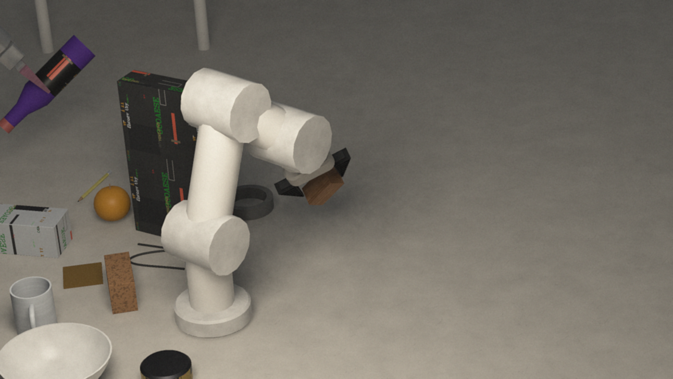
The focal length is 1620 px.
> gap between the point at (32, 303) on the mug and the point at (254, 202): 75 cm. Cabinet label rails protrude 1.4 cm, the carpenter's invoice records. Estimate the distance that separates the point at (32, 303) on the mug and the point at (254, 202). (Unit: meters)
0.75 m
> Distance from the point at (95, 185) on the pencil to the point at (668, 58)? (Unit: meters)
1.73 m
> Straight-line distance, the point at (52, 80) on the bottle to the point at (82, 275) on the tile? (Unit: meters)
0.58 m
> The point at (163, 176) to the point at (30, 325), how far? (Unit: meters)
0.54 m
